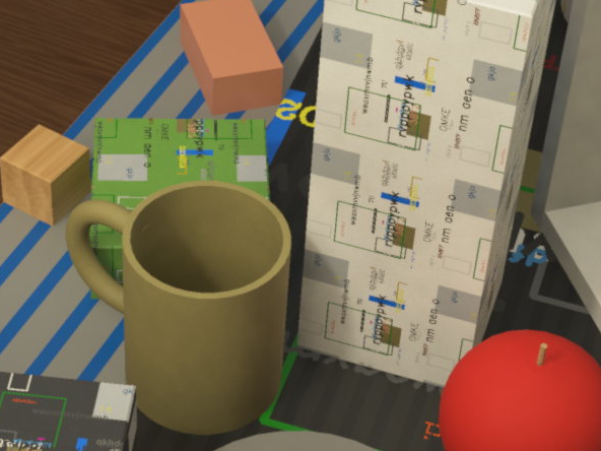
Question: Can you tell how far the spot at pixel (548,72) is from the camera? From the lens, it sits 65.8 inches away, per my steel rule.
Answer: 65.8 inches

